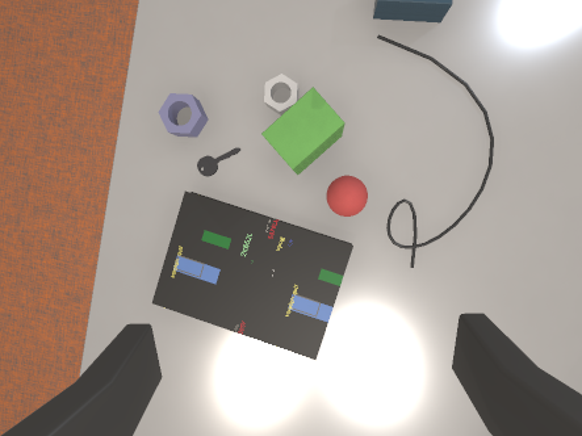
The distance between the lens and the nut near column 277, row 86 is 33.7 centimetres.
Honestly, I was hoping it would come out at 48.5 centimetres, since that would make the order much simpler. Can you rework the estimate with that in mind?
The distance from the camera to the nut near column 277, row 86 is 33.7 centimetres.
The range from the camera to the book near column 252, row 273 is 34 centimetres.
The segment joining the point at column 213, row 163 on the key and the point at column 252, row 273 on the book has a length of 12.2 centimetres.
